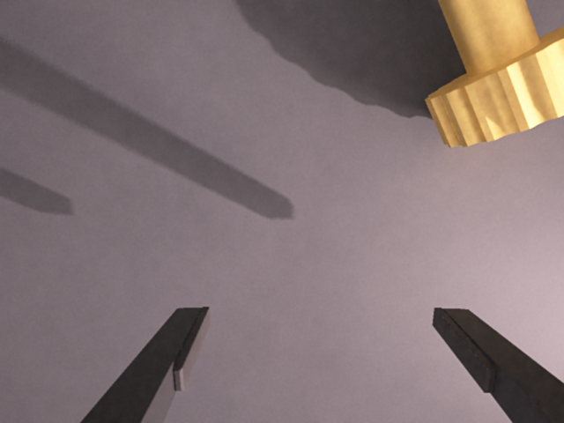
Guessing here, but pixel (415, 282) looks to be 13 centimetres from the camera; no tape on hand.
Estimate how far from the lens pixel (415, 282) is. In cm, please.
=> 11.8 centimetres
